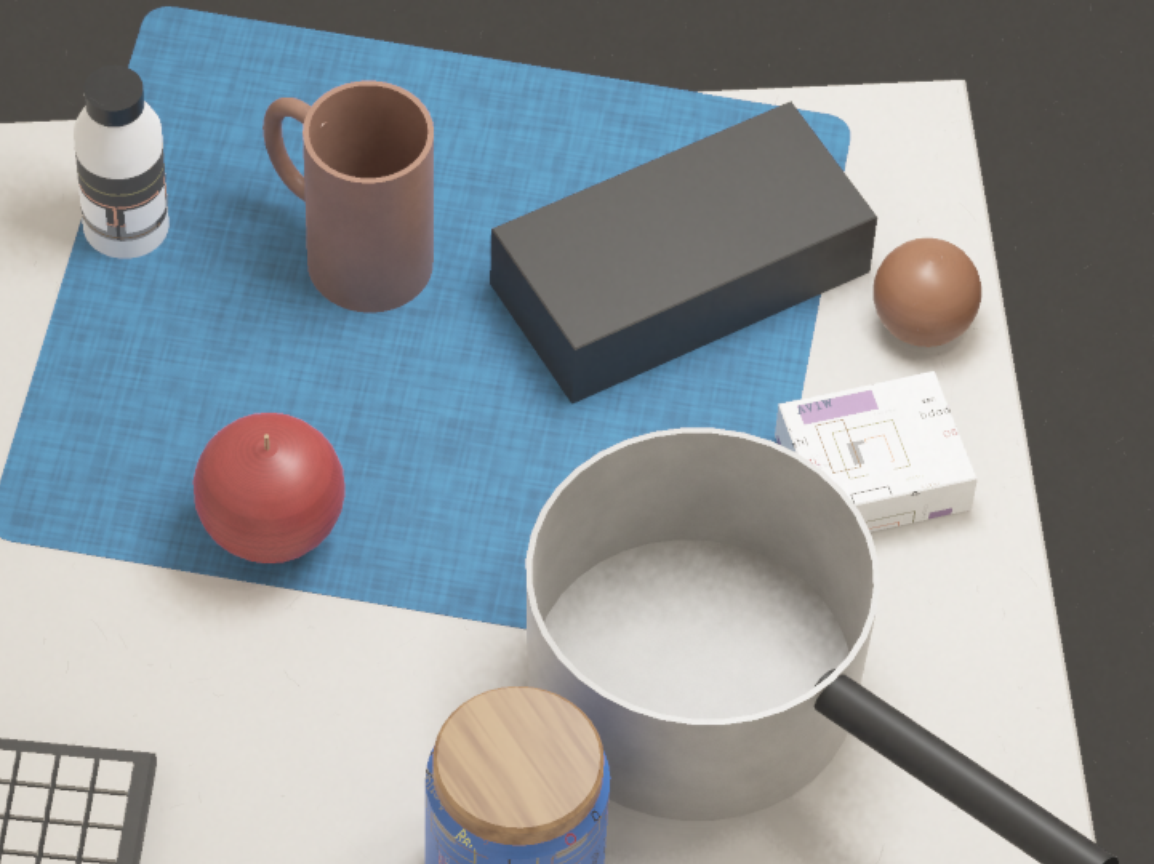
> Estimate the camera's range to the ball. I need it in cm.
225 centimetres.
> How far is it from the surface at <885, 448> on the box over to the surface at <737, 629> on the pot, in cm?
12 centimetres.
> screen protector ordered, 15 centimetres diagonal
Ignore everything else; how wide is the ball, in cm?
6 centimetres.
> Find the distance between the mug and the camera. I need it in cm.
221 centimetres.
